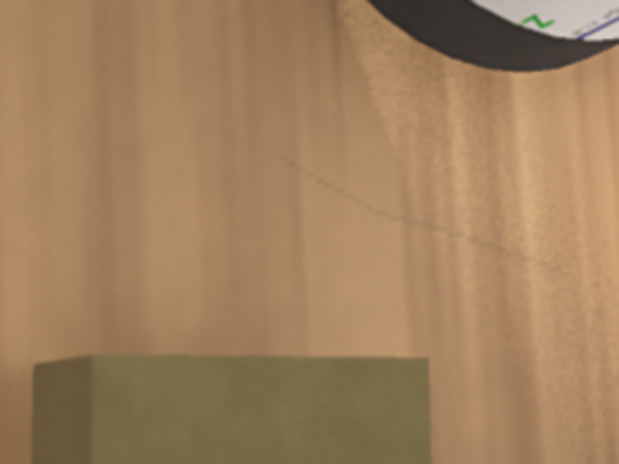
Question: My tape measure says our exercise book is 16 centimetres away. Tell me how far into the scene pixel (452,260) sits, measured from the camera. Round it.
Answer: 14 centimetres

